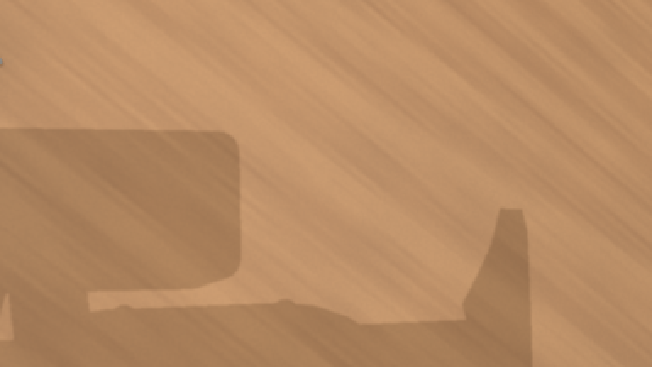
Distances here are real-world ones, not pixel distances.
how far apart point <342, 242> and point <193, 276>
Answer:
~34 mm
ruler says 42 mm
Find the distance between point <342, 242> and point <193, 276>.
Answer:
42 mm
